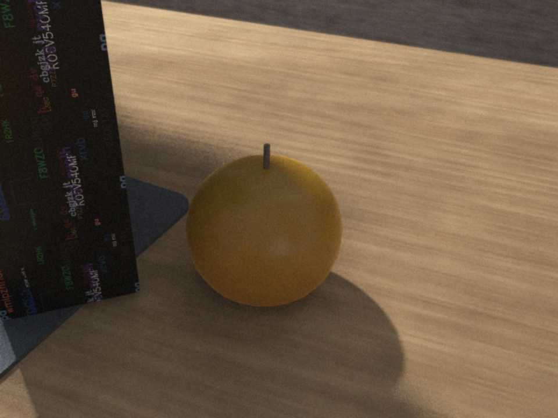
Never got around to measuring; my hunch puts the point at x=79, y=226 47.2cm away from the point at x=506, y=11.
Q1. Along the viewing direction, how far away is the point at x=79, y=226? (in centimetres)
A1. I'd estimate 21.9 centimeters.

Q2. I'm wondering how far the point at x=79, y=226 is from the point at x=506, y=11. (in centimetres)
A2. Close to 226.8 centimeters.

